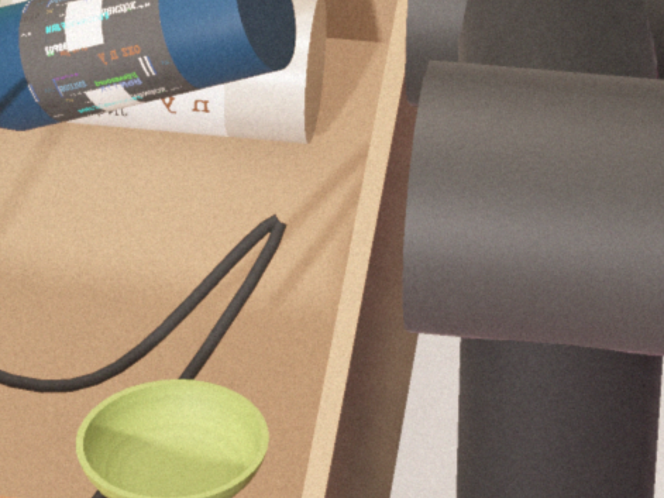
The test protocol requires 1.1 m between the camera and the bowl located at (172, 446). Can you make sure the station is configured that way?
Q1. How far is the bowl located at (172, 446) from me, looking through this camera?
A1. around 1.8 m

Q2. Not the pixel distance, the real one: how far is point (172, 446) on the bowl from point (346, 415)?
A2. around 0.1 m

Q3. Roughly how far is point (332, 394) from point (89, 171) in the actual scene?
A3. around 0.4 m

